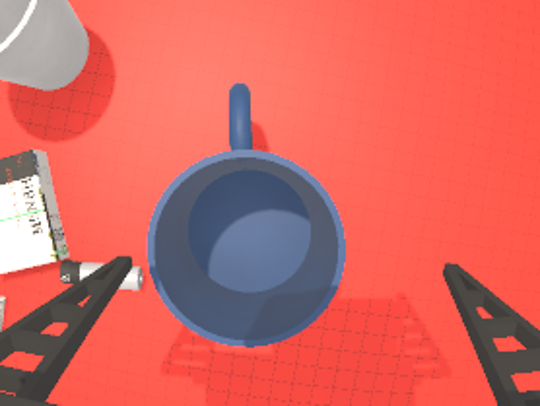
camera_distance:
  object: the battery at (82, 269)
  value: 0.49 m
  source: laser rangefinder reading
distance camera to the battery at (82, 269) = 0.49 m
